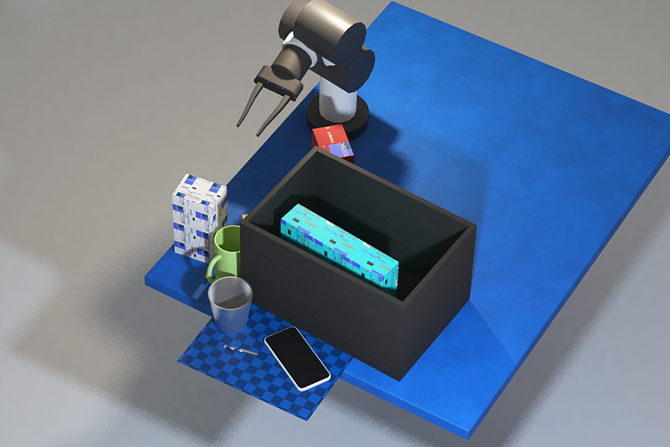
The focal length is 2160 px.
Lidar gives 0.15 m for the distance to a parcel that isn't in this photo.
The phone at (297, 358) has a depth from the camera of 4.23 m.
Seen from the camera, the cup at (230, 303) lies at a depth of 4.31 m.
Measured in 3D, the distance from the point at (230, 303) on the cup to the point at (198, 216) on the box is 0.18 m.
